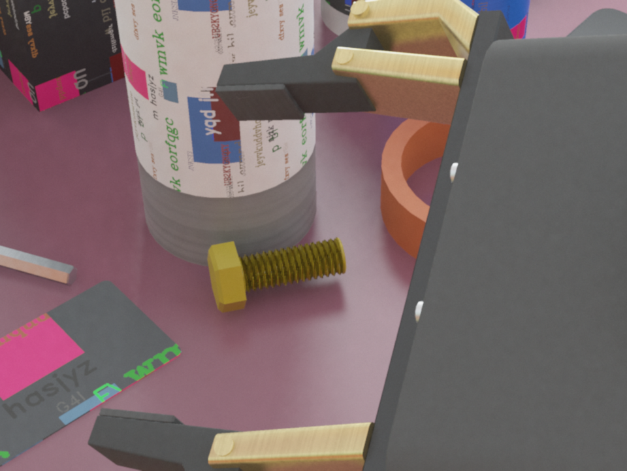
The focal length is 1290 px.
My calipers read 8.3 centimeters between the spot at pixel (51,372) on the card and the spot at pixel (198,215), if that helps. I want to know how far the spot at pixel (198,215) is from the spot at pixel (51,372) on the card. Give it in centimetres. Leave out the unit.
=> 8.3
